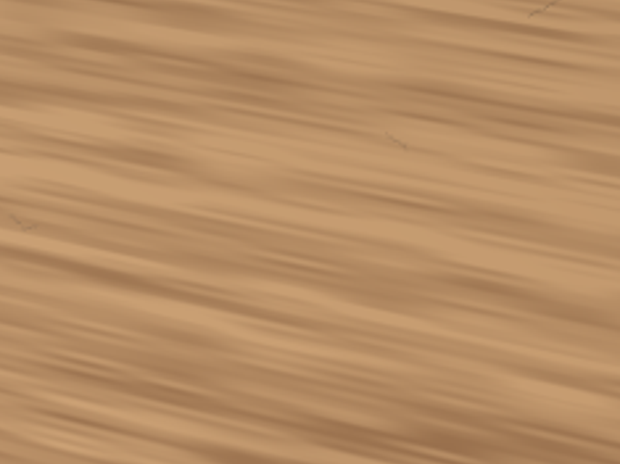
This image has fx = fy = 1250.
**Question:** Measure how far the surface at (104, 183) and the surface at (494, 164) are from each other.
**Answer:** 8.8 cm

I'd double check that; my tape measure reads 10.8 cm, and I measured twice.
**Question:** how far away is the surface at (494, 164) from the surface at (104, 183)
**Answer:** 10.8 cm

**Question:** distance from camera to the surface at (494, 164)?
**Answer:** 32.2 cm

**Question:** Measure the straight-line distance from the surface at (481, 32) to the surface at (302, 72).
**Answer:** 5 cm

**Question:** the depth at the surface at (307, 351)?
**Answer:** 32.5 cm

